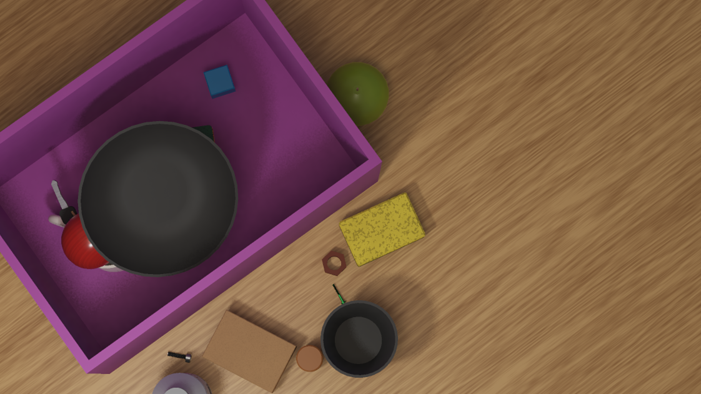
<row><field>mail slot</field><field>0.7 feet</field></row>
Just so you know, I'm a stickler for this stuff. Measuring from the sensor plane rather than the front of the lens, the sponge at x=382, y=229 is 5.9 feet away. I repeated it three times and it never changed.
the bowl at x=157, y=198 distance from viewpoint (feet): 5.6
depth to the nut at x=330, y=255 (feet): 5.9
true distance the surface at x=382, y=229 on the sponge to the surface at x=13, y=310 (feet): 1.1
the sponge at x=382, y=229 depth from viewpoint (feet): 5.9
